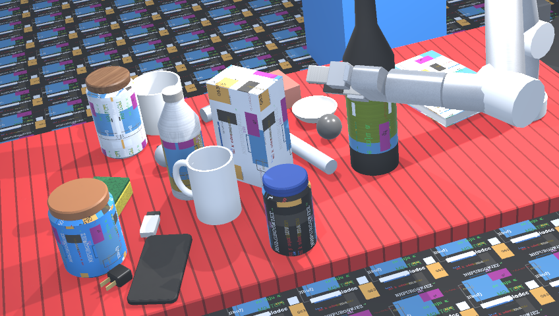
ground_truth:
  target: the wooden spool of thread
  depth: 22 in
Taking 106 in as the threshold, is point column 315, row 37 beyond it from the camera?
Yes
